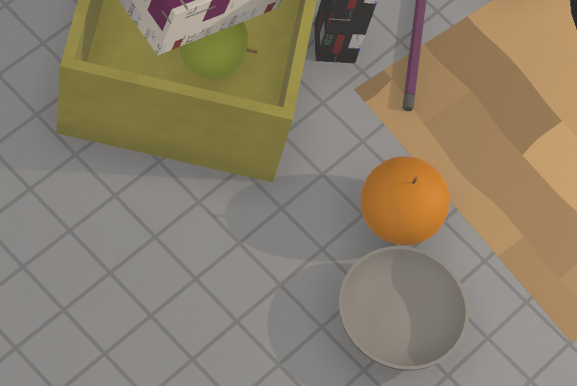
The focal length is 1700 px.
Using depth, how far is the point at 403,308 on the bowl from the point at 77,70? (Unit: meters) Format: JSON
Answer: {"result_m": 0.4}
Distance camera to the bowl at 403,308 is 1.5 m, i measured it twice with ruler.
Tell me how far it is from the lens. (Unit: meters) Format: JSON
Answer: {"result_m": 1.5}
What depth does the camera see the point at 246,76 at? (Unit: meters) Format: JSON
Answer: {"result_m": 1.6}
